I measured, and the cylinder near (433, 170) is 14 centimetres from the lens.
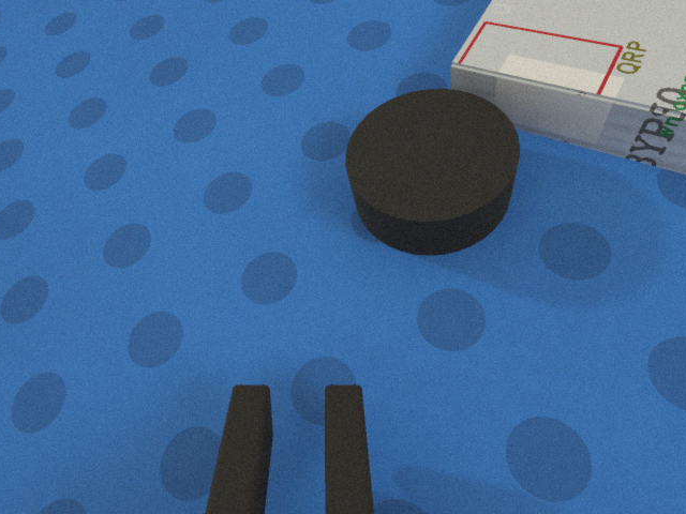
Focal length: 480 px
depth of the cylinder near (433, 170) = 14 centimetres.
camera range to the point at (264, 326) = 14.7 centimetres.
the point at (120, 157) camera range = 19.5 centimetres.
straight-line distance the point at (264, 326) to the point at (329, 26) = 14 centimetres.
